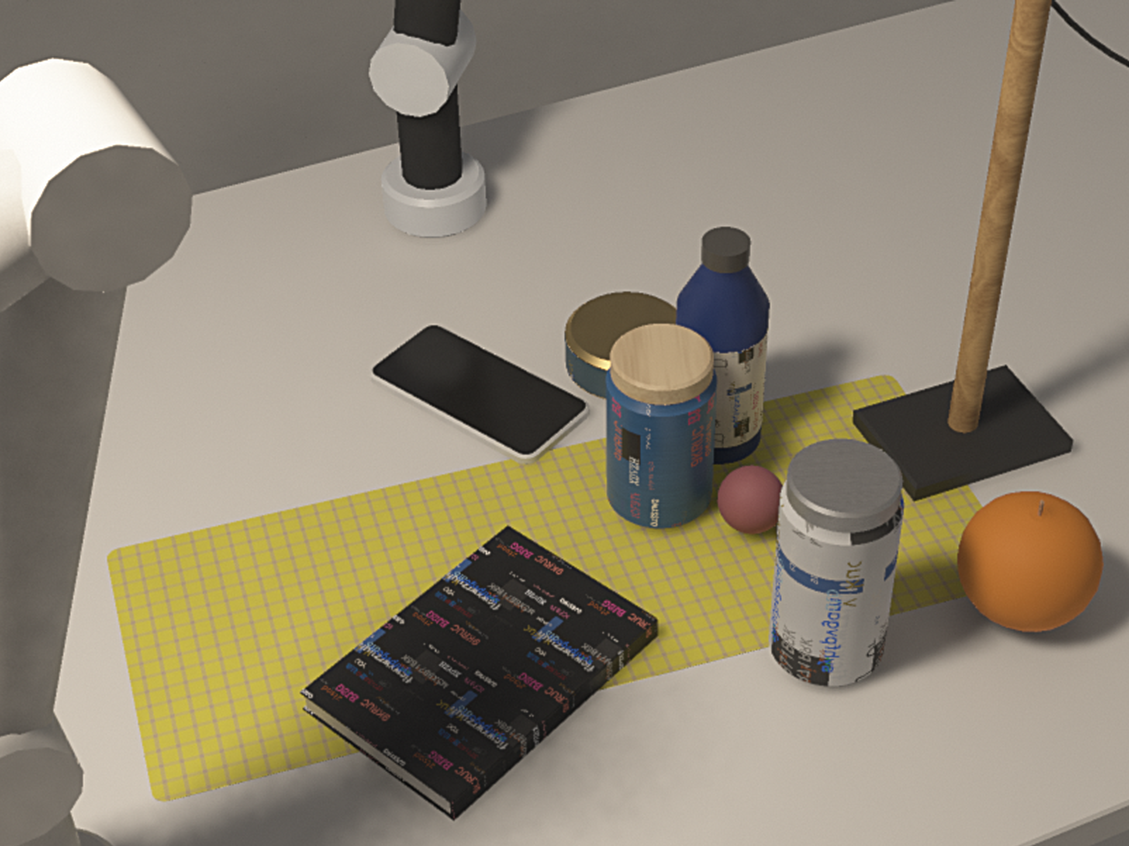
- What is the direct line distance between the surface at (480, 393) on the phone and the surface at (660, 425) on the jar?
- 0.193m or so.
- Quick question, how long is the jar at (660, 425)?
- Roughly 0.129m at its longest.
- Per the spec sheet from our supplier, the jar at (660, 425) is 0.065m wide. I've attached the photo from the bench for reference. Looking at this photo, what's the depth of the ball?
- The depth is 1.175m.
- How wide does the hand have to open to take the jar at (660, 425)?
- No need to estimate: it's 0.065m.
